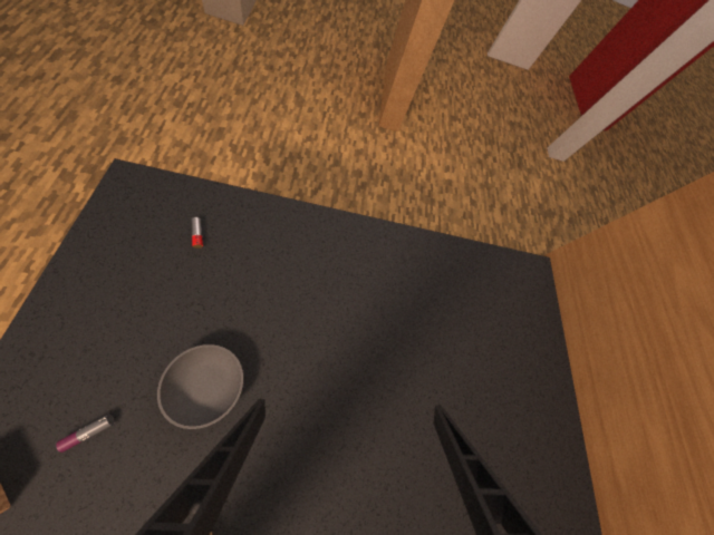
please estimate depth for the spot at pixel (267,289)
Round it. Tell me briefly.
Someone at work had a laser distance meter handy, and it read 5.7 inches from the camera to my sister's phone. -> The camera is 18 inches from the spot at pixel (267,289).
